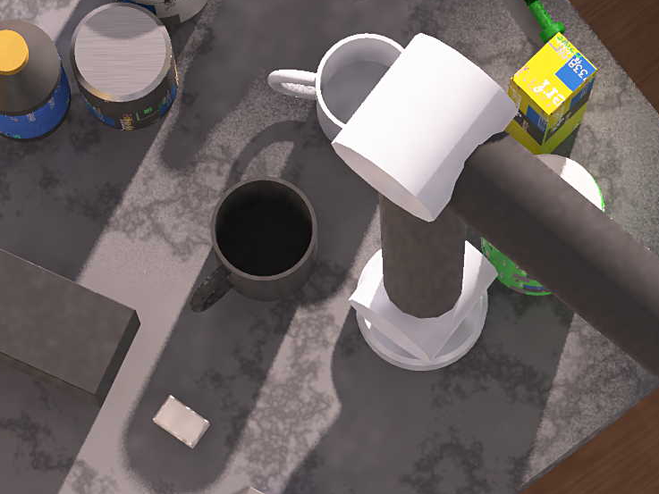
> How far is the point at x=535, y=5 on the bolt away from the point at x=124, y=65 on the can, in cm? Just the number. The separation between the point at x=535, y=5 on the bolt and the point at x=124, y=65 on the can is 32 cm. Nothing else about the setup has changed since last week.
32
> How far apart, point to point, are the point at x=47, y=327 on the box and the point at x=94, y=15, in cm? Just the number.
23
